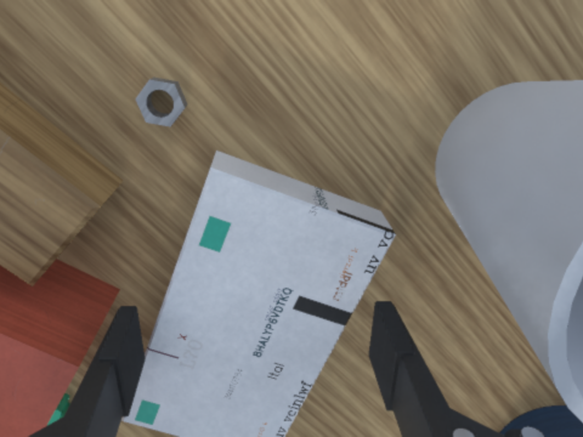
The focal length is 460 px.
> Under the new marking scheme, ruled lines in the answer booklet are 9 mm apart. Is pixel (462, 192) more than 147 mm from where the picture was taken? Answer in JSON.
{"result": false}
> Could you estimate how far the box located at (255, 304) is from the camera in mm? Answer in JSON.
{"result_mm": 148}
